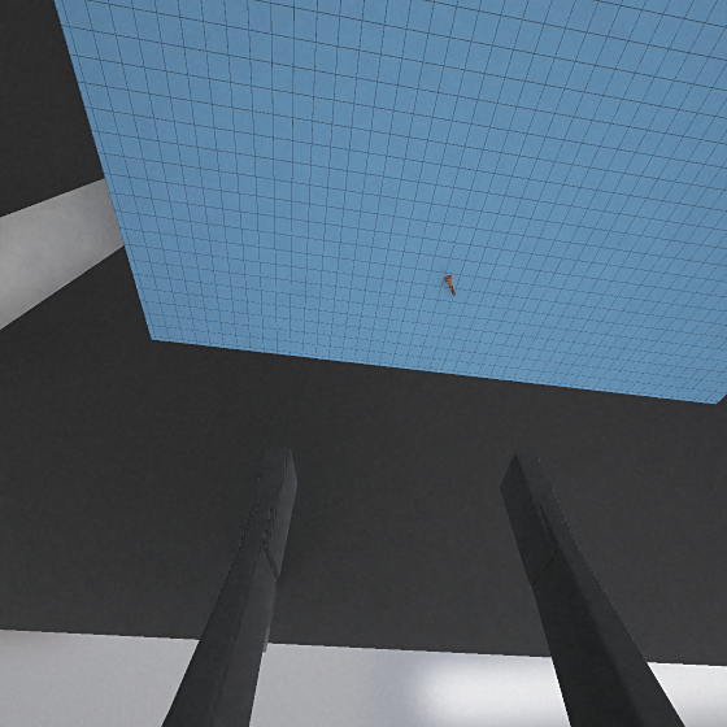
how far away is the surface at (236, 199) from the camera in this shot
275 mm from the camera.
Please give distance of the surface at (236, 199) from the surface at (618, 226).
My estimate is 304 mm.
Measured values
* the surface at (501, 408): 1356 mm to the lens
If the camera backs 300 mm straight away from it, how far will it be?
That would be 1656 mm.
